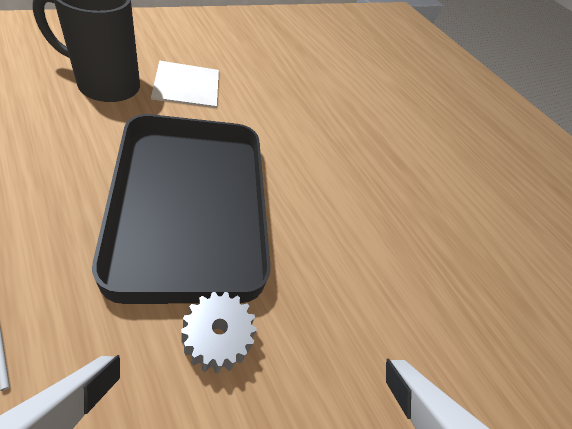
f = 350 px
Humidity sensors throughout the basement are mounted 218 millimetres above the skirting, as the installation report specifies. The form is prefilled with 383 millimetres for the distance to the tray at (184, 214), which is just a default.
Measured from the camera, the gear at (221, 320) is 252 millimetres away.
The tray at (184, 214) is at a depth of 316 millimetres.
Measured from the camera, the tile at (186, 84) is 423 millimetres away.
